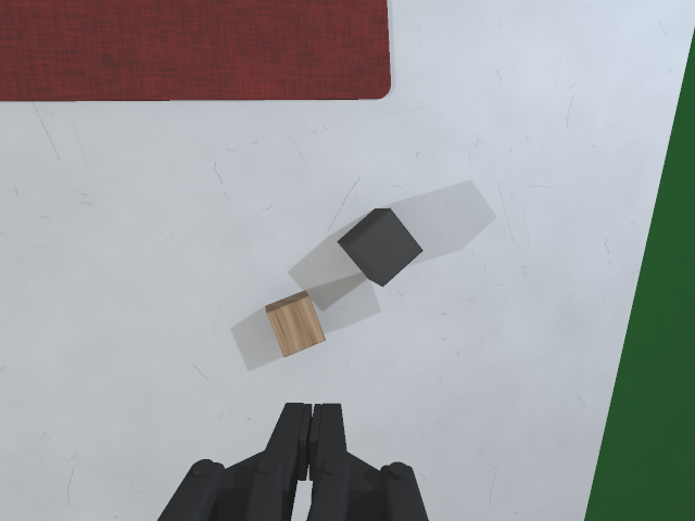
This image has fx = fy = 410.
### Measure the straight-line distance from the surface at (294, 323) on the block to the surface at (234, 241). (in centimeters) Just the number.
7.2

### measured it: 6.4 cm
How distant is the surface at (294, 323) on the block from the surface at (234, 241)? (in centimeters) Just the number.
6.4

